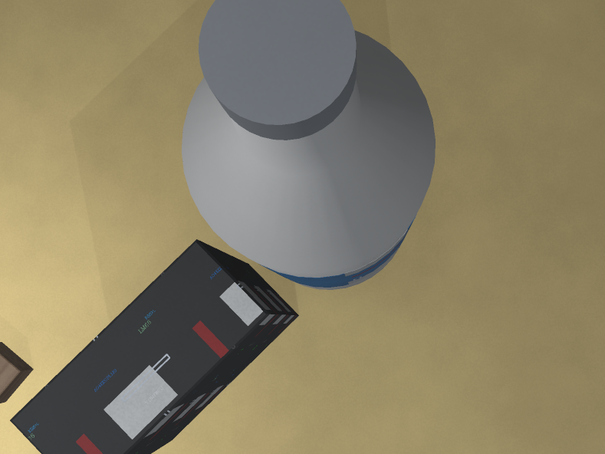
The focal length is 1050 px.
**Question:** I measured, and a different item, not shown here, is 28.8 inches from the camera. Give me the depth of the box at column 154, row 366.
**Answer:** 13.4 inches

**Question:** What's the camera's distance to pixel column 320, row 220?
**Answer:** 11.2 inches

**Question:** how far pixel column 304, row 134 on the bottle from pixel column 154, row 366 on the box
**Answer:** 5.9 inches

